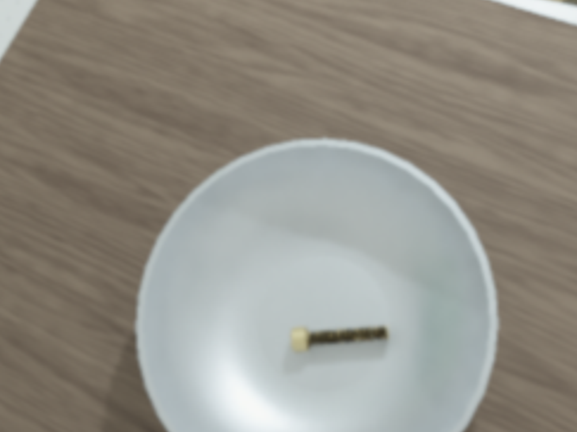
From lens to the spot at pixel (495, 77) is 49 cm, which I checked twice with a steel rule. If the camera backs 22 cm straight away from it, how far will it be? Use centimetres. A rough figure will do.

71 cm

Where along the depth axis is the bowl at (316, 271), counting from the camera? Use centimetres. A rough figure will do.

47 cm

